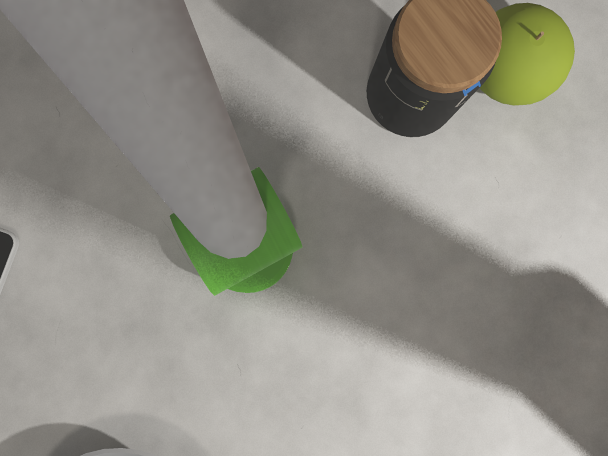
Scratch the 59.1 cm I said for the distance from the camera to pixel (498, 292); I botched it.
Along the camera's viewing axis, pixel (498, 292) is 56.3 cm out.
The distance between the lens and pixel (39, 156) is 56.1 cm.
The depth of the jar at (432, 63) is 44.2 cm.
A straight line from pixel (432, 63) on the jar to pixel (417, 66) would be 0.9 cm long.
